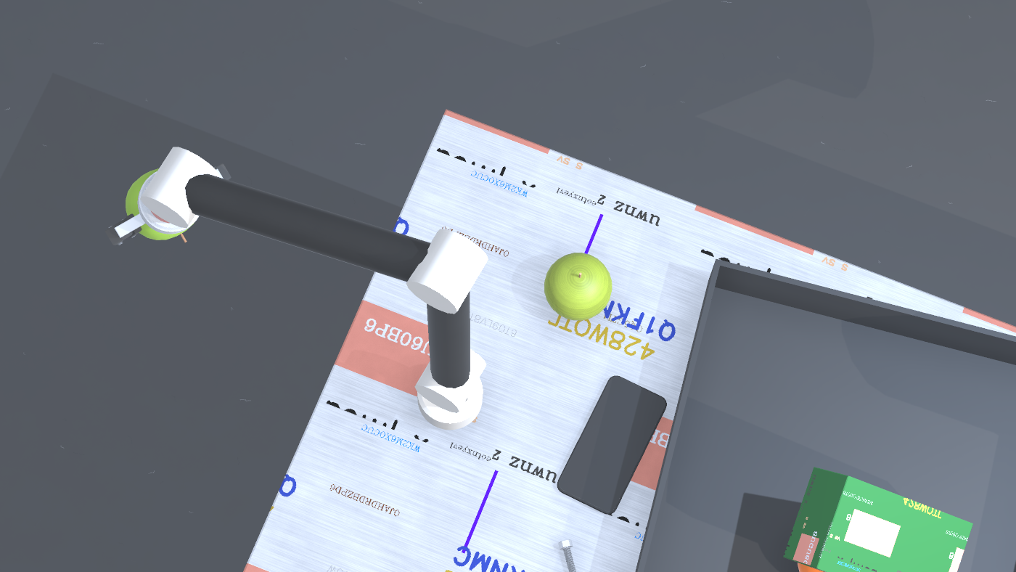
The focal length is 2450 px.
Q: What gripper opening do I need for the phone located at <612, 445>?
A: For the phone located at <612, 445>, the width is 0.07 m.
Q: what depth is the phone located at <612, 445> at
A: The phone located at <612, 445> has a depth from the camera of 2.59 m.
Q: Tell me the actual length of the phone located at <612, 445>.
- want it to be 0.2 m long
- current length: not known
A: Along its longest axis, the phone located at <612, 445> measures 0.14 m.
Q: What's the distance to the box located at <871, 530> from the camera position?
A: The range from the camera to the box located at <871, 530> is 2.43 m.
